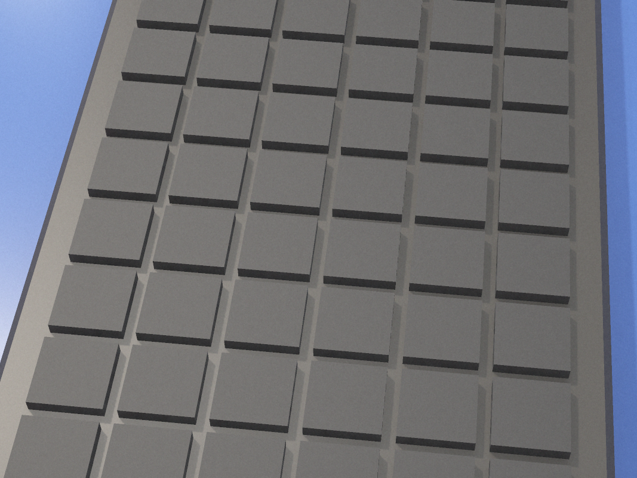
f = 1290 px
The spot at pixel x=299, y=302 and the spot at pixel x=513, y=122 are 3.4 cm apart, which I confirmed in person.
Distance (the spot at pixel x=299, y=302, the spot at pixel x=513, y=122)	3.4 cm.
